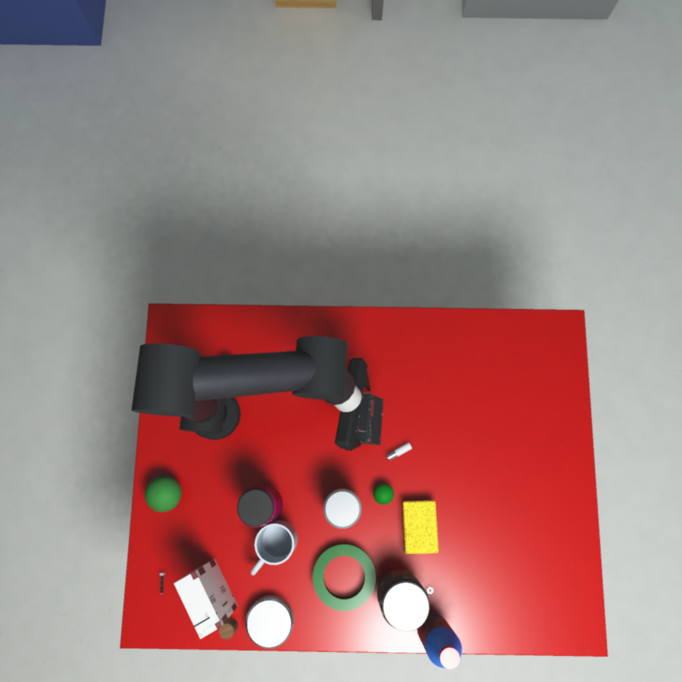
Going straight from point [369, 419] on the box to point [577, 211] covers 144 cm.
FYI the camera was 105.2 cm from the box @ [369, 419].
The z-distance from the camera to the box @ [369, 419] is 105.2 cm.
